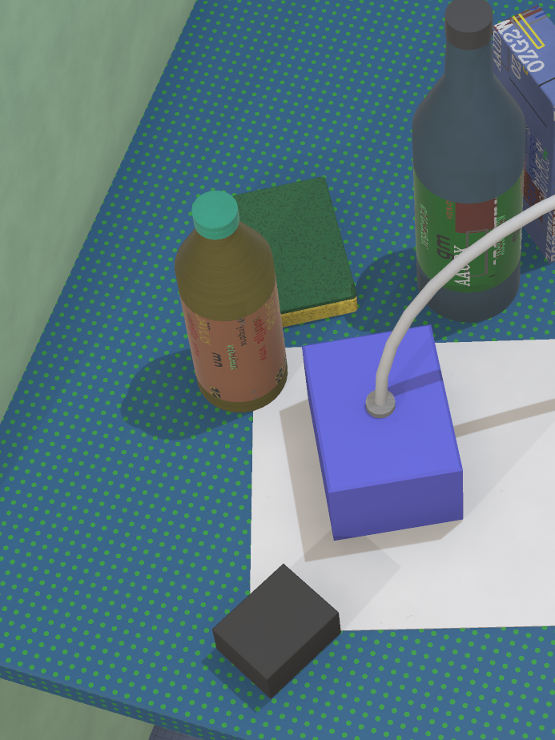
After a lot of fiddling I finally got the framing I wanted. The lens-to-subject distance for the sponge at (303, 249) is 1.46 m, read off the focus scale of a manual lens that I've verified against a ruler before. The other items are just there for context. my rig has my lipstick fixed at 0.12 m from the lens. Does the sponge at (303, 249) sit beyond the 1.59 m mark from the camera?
No.
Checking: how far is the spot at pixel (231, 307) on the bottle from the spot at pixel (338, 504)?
Straight line: 0.14 m.
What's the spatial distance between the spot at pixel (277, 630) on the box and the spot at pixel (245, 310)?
I get 0.19 m.
